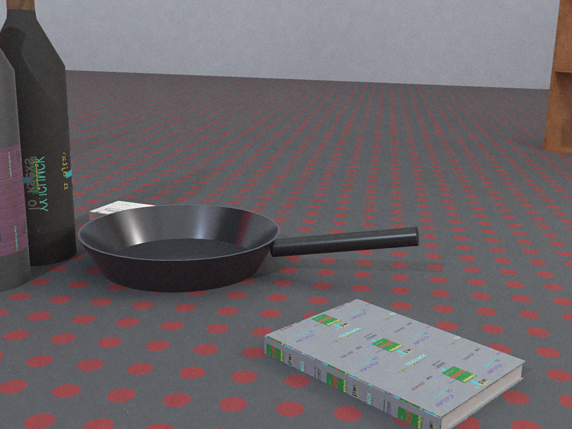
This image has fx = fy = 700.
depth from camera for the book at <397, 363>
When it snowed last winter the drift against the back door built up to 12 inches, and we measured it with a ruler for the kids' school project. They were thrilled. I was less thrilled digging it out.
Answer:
22.8 inches.
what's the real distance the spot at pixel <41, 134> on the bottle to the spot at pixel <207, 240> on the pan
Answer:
Estimated: 9.9 inches.
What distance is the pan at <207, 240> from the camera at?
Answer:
Somewhere near 37.2 inches.
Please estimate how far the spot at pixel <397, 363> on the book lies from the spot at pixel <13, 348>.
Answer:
13.4 inches
